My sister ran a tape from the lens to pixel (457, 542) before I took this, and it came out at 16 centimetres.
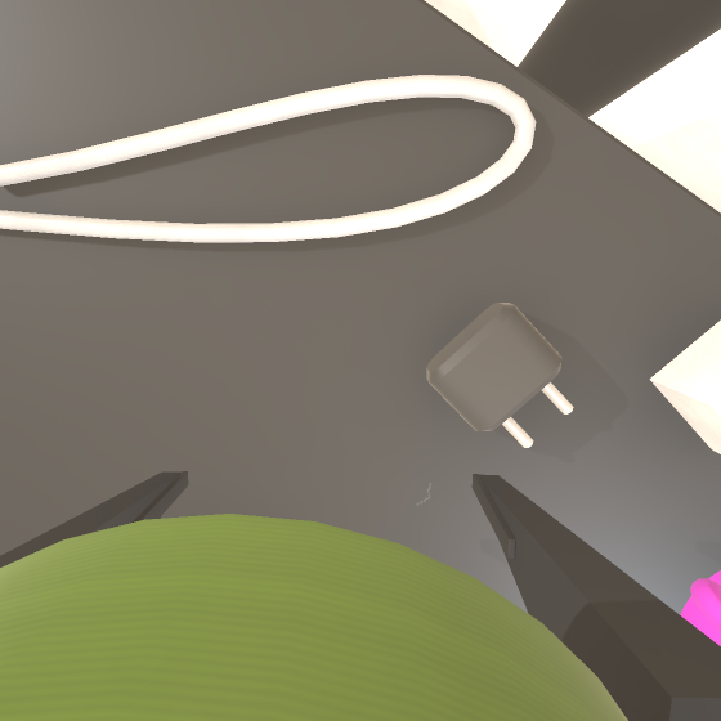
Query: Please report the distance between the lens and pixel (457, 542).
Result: 16 centimetres
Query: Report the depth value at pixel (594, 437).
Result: 15.2 centimetres
